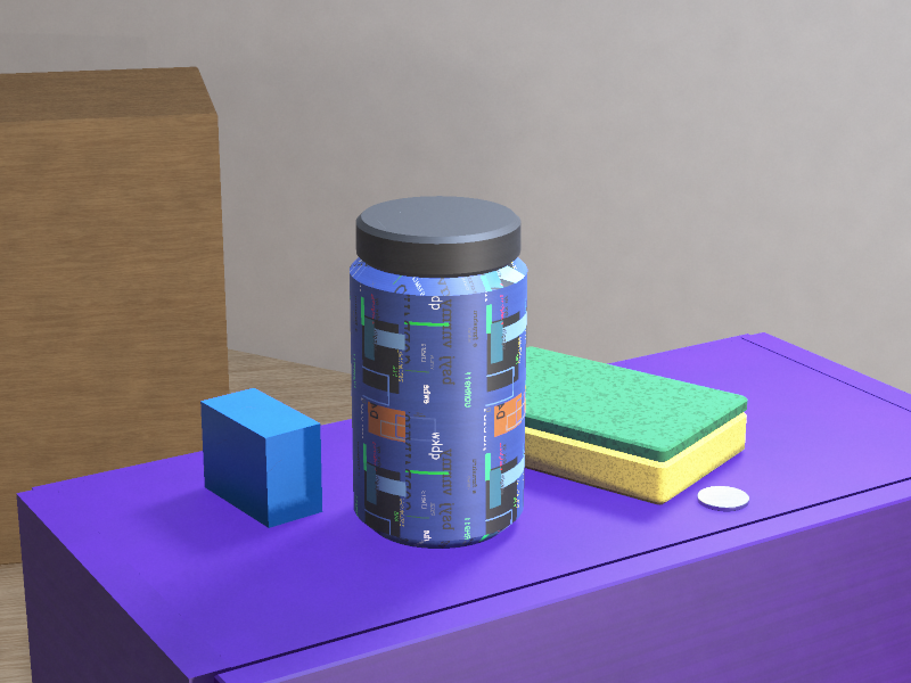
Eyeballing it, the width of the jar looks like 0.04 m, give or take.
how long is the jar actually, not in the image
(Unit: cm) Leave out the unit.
12.9
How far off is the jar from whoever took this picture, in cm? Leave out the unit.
64
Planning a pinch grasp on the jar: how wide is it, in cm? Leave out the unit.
6.3
